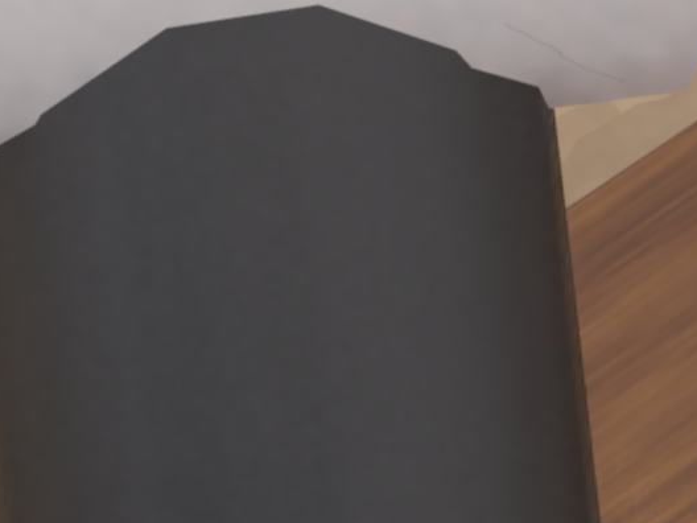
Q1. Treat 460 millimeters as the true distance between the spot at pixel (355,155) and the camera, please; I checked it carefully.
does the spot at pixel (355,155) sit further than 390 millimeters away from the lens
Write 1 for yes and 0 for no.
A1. 1

